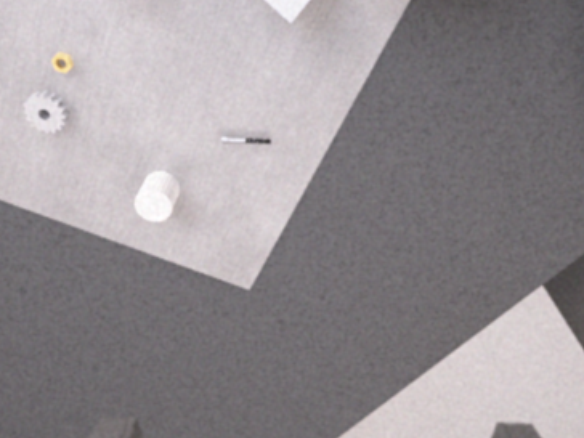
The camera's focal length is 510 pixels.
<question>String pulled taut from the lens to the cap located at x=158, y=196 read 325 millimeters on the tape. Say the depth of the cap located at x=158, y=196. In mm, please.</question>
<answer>According to the information above, 325 millimeters.</answer>
